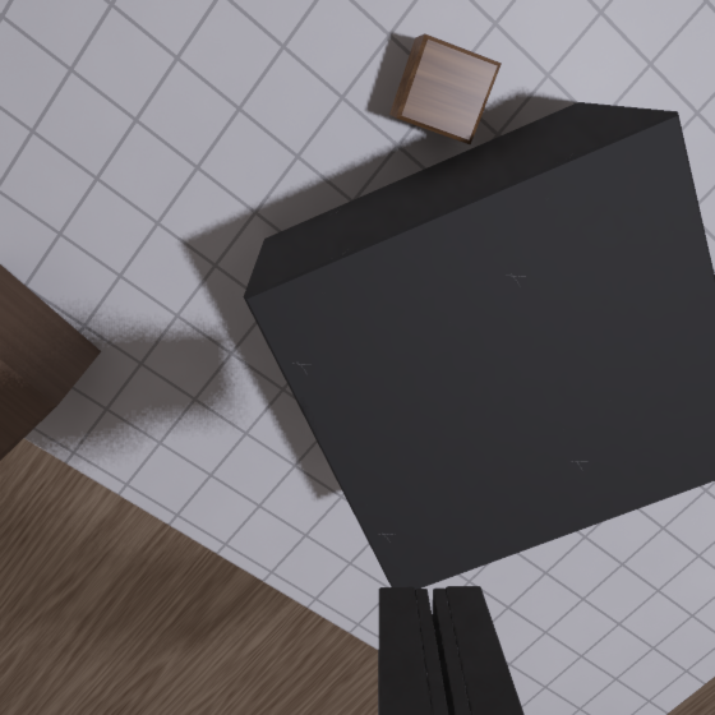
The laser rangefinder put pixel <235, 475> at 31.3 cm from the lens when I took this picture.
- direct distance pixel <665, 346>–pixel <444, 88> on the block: 11 cm
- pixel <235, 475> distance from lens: 31.3 cm
